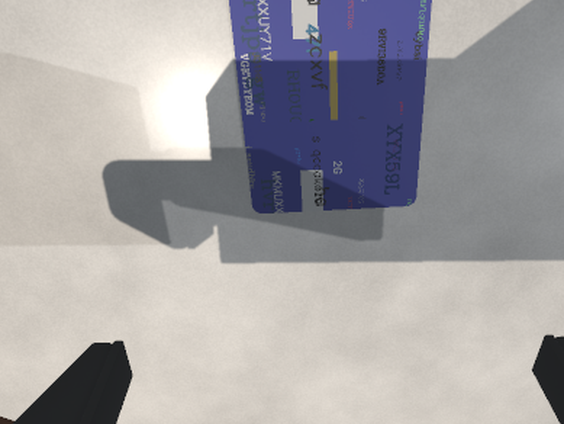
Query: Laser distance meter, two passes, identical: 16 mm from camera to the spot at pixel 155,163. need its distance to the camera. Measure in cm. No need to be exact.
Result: About 16 cm, going by the photo. Is 16 mm a typo?
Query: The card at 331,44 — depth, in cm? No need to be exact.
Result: ~14 cm.
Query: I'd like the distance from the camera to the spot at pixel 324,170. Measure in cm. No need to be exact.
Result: ~15 cm.
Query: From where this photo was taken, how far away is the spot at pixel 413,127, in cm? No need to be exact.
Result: ~15 cm.
